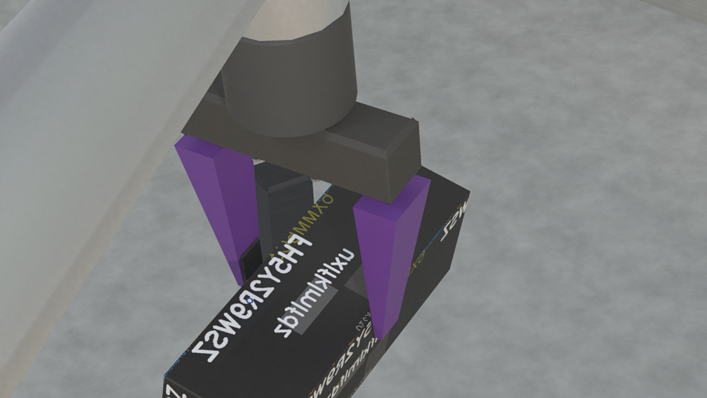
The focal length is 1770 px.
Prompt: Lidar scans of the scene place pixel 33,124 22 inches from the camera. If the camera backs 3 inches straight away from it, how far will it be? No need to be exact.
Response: That would be 25 inches.

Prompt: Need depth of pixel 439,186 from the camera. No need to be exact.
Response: Depth: 45 inches.

